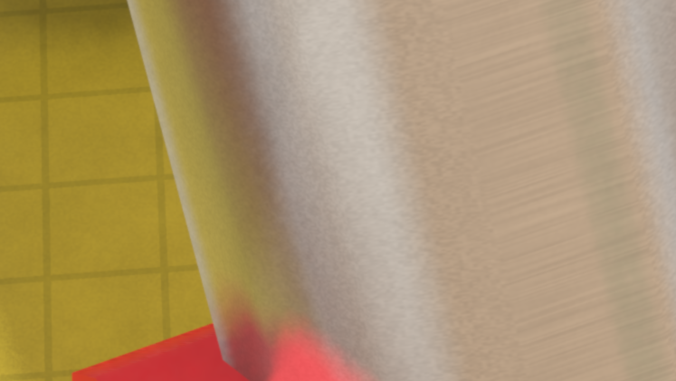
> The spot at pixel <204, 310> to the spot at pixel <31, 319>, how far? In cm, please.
3.7 cm
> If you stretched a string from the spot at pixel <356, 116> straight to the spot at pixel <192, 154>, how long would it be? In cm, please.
3.2 cm
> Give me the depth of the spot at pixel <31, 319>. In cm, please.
77.3 cm
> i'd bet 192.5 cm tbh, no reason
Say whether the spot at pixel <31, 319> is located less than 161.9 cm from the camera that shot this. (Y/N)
Y
